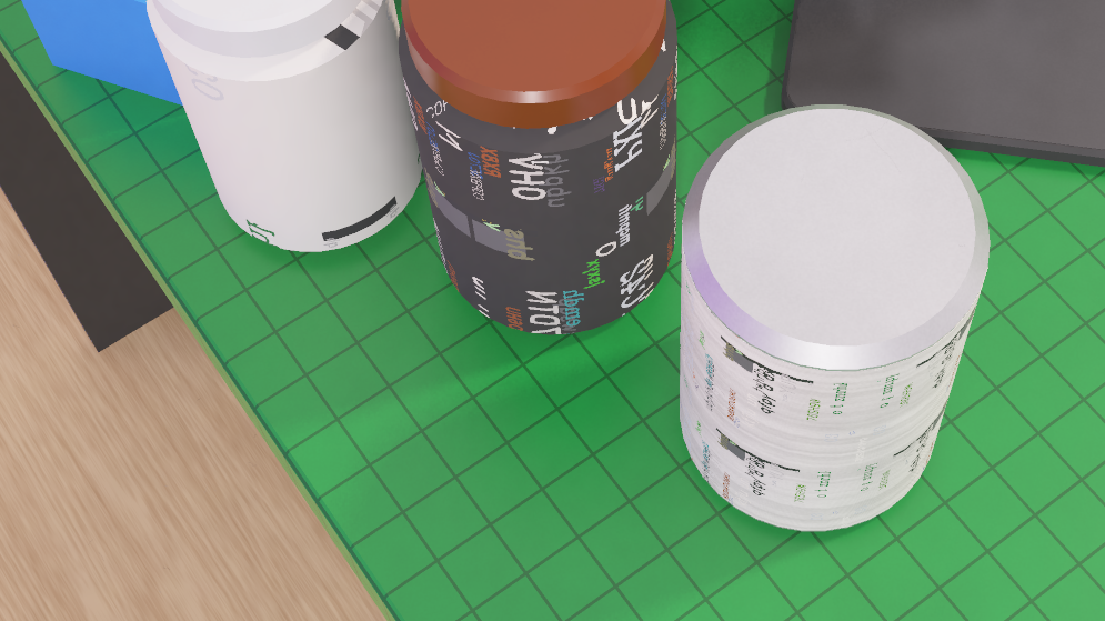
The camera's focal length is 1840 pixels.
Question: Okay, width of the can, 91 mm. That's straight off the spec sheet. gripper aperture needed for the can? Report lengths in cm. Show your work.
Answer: Actual size = 9.1 cm (from the question)
There's nothing to calculate: the width is 9.1 cm.
